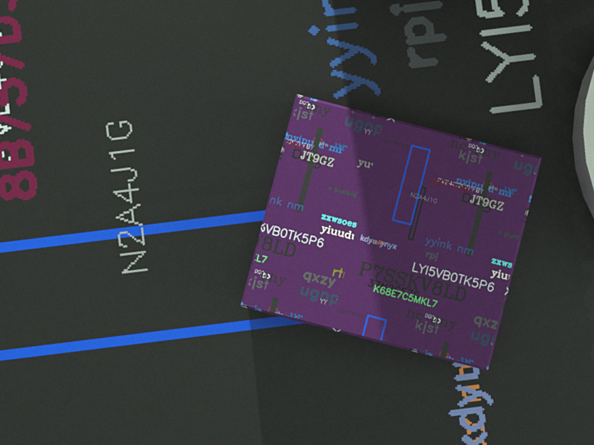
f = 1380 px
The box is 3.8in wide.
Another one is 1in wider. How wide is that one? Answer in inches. 4.8in
